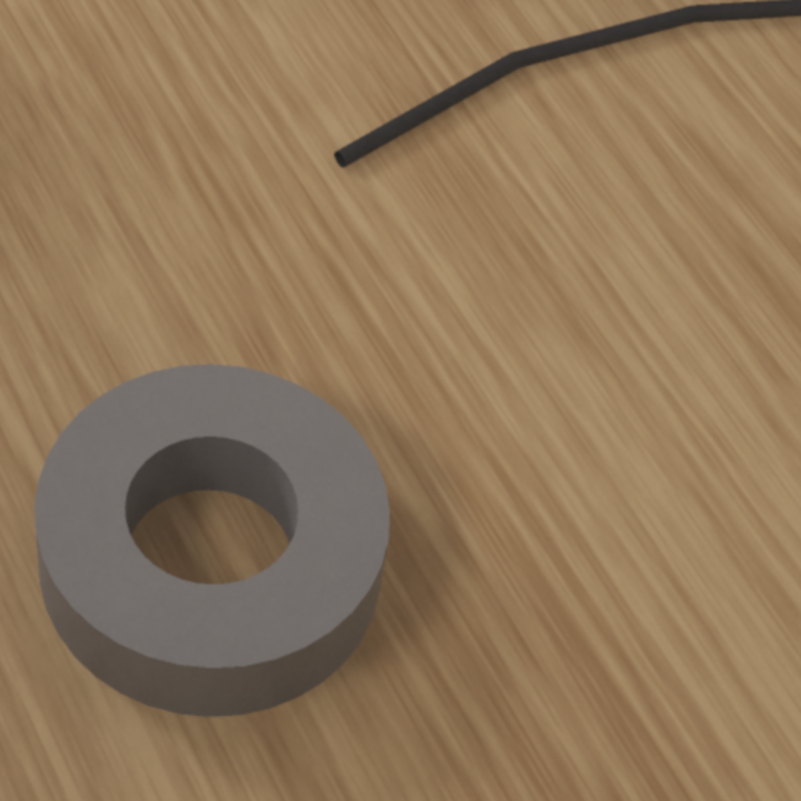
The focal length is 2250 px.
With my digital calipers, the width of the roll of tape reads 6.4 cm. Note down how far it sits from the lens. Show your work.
Physical size = 6.4 cm (given)
Edges: (37, 541), (387, 541)
Apparent size = 387 − 37 = 350 px
Distance = focal length × physical size / apparent size = 2250 × 6.4 / 350 = 41.1 cm
